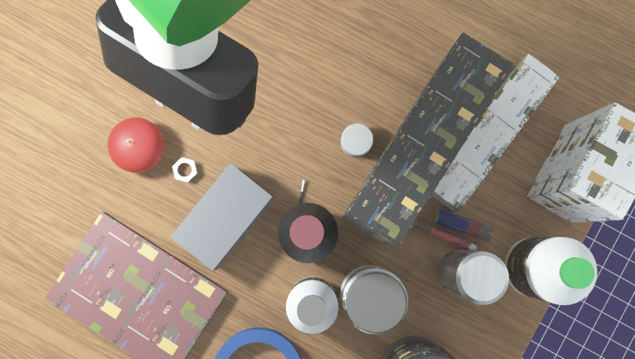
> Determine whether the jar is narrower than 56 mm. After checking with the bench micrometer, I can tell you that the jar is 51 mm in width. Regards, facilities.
Yes
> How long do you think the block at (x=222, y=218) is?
Around 81 mm
